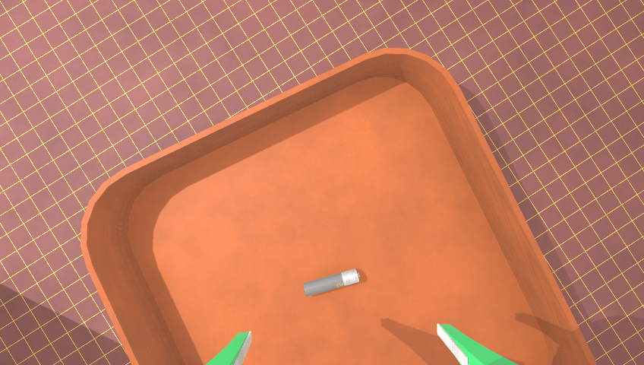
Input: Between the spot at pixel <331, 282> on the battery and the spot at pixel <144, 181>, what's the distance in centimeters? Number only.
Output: 16.7
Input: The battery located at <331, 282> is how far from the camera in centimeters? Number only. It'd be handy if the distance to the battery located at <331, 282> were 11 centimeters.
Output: 22
